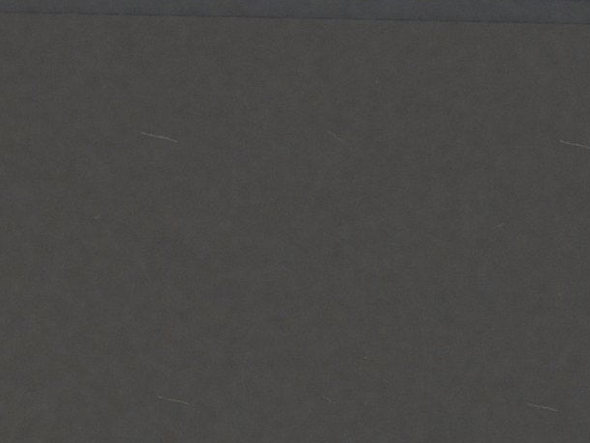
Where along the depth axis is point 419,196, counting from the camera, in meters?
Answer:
0.615 meters
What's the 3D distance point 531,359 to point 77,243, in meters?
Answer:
0.136 meters
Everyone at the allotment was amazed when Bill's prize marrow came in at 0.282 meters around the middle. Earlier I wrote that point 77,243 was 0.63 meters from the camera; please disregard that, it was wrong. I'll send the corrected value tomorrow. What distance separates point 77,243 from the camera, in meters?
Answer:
0.632 meters
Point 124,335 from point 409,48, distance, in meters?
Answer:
0.137 meters
